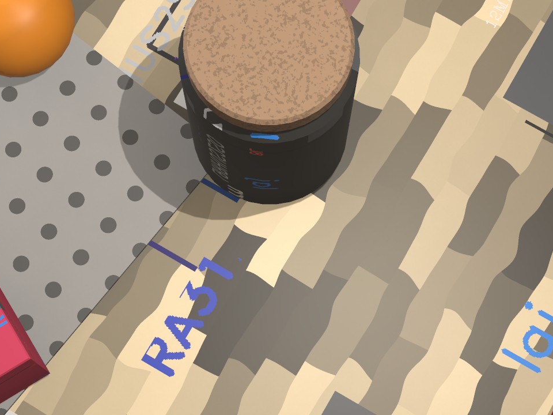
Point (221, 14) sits 656 millimetres from the camera.
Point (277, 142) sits 662 millimetres from the camera.
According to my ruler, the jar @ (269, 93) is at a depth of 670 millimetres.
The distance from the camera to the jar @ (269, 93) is 670 millimetres.
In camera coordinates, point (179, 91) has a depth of 835 millimetres.
